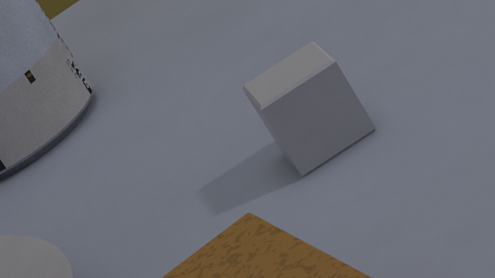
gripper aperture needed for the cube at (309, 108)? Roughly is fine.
3 centimetres

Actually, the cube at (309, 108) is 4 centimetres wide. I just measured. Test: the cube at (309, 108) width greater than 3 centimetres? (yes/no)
yes

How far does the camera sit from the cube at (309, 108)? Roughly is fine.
85 centimetres

